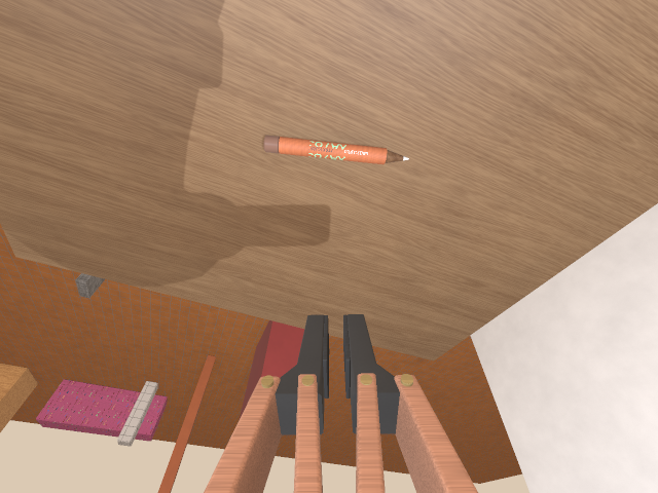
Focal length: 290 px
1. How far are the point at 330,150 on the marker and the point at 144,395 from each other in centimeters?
276.8 cm
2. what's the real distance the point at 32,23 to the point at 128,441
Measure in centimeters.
267.8 cm
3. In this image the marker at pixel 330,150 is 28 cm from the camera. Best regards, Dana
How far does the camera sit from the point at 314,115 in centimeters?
27.4 cm
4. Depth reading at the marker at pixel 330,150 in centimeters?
28 cm
